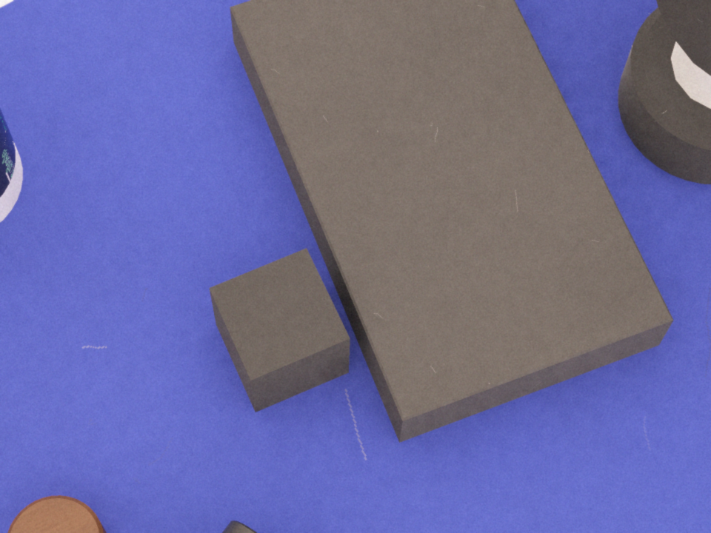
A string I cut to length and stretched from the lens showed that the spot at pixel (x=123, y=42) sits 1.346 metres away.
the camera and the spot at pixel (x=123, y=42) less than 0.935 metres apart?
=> Nope.
